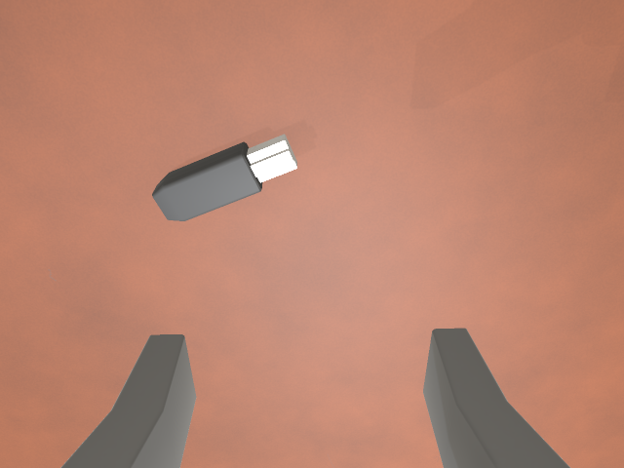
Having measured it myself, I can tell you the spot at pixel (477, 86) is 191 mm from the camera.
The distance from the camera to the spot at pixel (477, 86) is 191 mm.
